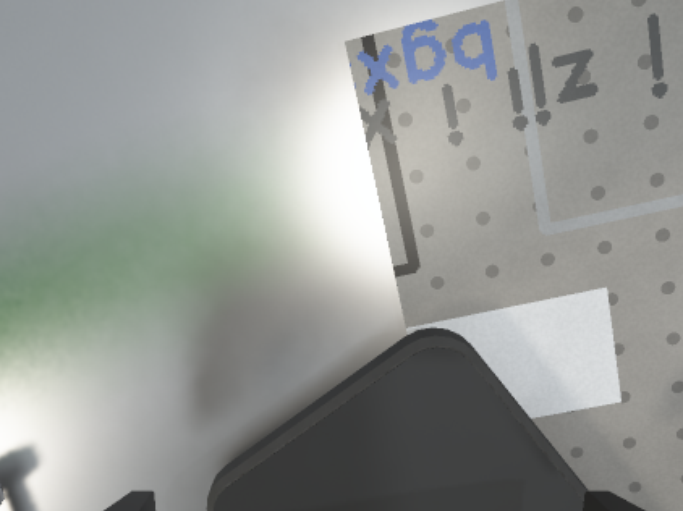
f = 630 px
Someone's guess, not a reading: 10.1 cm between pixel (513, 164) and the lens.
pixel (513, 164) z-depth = 13.4 cm
